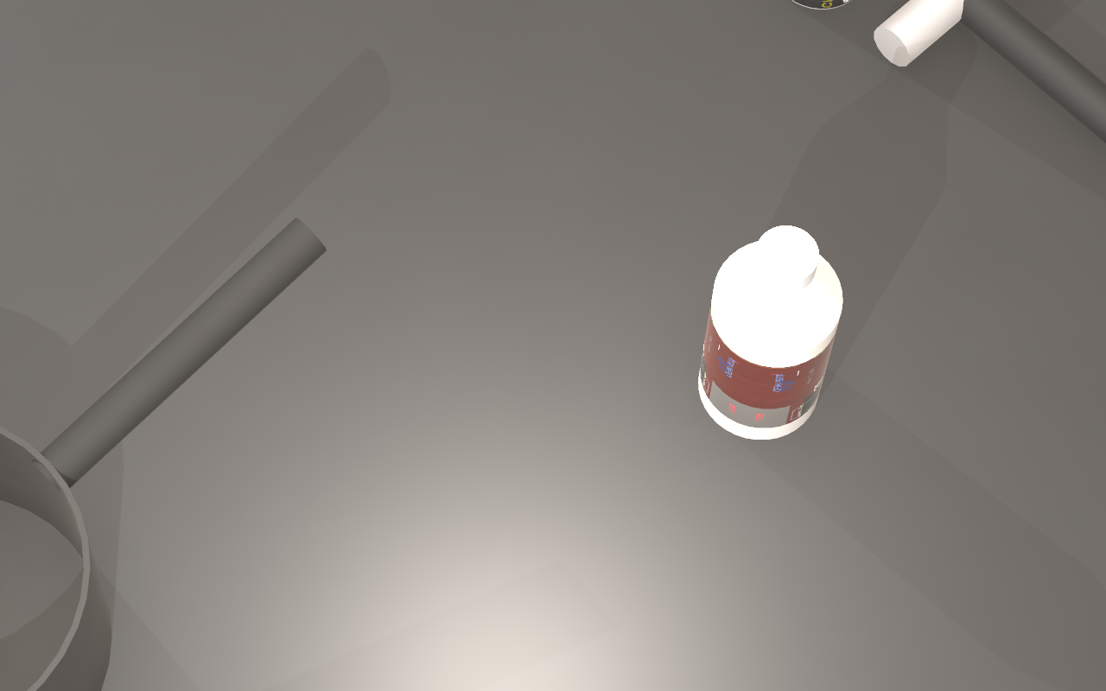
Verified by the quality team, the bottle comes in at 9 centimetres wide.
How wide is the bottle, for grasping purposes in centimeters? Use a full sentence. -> The width across the bottle works out to 9 centimetres.
